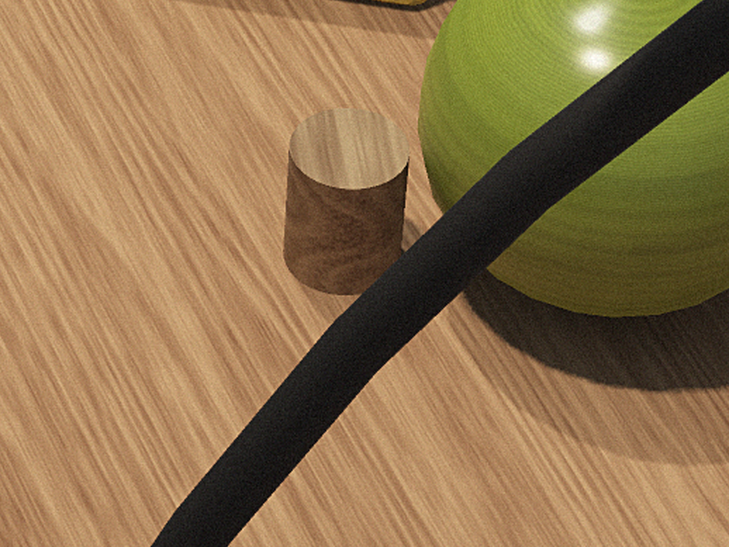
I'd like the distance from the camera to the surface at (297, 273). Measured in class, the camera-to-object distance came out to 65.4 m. 65.4 m can't be right. It looks like about 65.4 cm.
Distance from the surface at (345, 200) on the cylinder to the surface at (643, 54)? 26.3 cm
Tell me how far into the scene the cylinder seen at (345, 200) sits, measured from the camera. 63.7 cm
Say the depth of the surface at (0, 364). 63.5 cm
